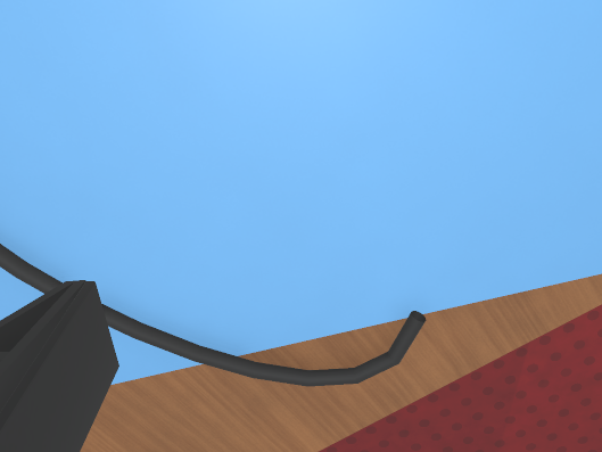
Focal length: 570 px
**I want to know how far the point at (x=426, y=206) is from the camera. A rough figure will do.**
about 19 cm

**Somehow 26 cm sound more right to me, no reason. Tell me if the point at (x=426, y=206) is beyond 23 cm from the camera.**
no

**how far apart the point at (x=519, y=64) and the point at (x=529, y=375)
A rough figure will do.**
about 132 cm

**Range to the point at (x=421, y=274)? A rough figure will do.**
about 20 cm

